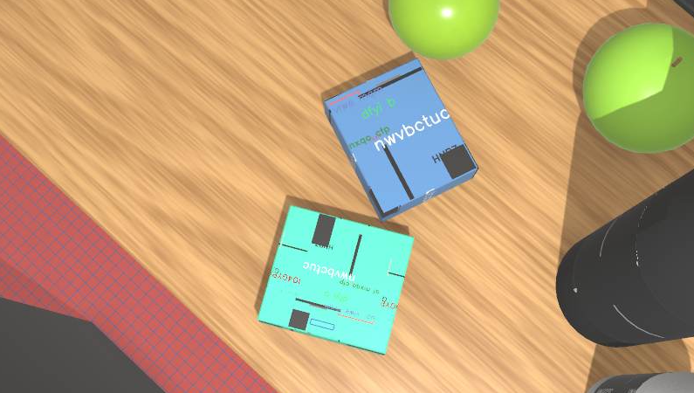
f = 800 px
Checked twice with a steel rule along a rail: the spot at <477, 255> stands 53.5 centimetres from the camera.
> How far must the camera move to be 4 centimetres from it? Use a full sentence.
It works out to 49.5 centimetres.
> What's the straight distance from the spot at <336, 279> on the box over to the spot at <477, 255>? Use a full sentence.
A string stretched from the spot at <336, 279> on the box to the spot at <477, 255> would measure 10 centimetres.
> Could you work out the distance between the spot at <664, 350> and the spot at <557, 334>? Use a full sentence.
The direct distance between the spot at <664, 350> and the spot at <557, 334> works out to 7 centimetres.
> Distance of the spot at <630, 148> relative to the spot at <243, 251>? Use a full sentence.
The straight-line distance between the spot at <243, 251> and the spot at <630, 148> is 26.1 centimetres.
